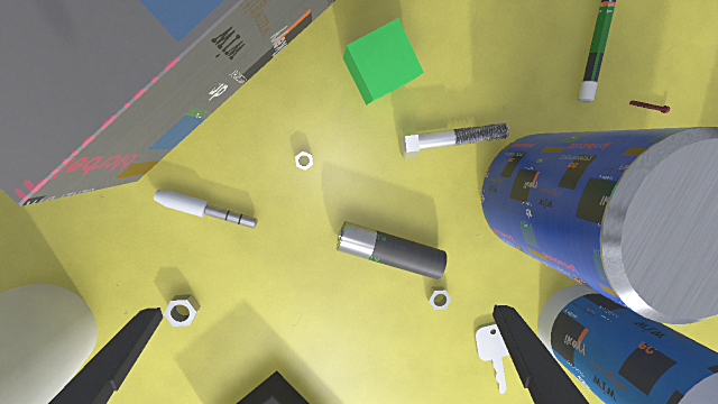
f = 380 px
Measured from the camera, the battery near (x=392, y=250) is 21.9 centimeters away.
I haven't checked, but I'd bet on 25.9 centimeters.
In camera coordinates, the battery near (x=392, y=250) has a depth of 21.9 centimeters.
